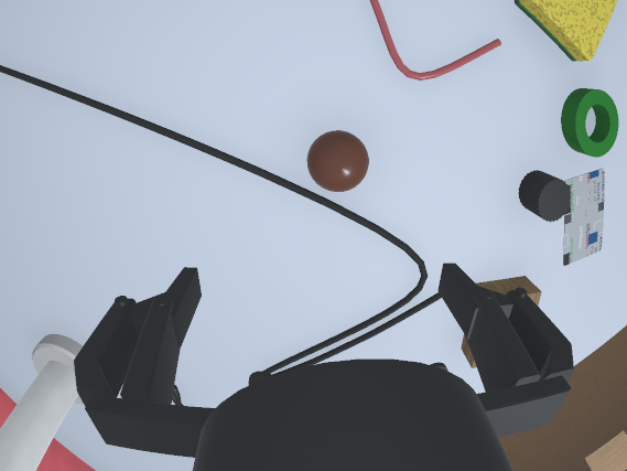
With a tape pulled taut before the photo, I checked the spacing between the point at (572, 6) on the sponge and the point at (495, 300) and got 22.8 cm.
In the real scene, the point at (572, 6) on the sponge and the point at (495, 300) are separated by 22.8 cm, point to point.
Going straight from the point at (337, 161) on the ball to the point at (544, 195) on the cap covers 15.2 cm.
